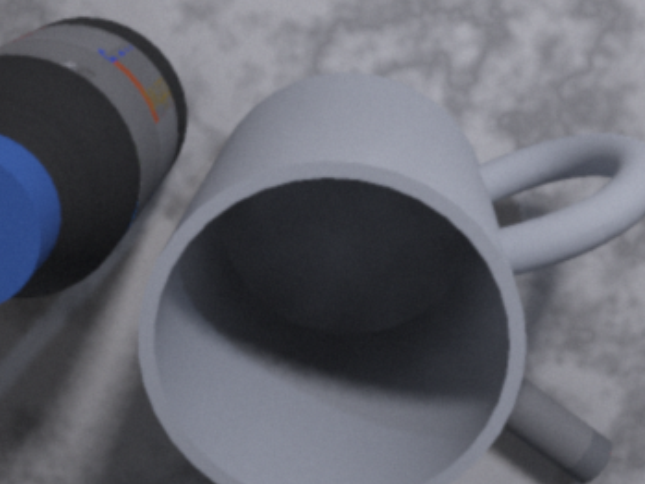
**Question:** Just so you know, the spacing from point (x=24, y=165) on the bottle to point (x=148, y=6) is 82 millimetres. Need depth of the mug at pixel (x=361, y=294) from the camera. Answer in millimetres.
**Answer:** 269 millimetres

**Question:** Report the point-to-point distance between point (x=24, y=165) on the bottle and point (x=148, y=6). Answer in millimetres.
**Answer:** 82 millimetres

